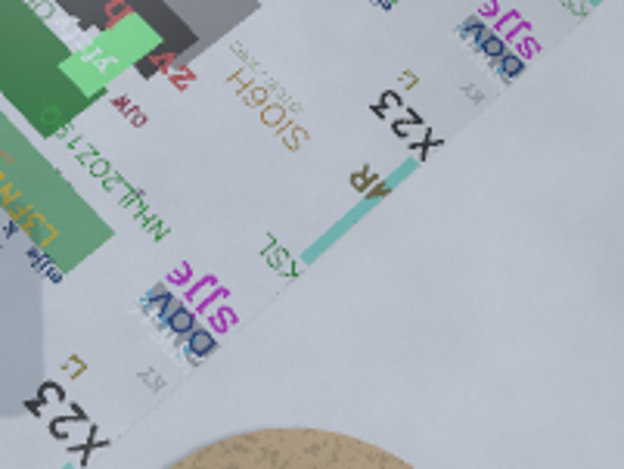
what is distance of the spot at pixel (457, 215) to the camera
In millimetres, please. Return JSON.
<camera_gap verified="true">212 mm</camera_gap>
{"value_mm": 212}

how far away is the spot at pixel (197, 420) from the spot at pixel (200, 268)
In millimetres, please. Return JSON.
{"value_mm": 32}

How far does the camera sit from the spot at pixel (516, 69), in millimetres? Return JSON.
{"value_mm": 229}

